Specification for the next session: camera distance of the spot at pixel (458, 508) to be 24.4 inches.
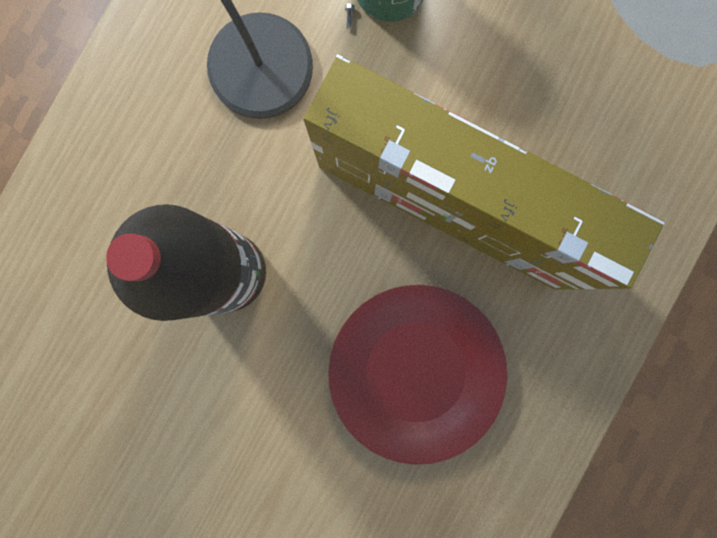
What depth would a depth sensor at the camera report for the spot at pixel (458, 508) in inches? 28.8
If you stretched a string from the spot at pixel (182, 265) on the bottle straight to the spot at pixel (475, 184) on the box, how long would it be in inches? 9.1
